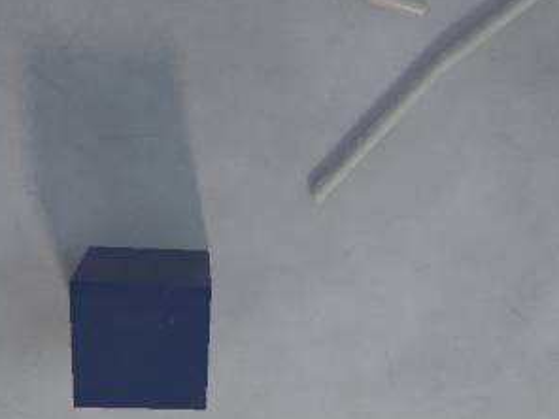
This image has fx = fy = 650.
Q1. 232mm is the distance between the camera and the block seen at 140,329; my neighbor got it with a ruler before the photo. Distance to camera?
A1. 232mm

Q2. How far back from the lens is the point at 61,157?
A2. around 267mm

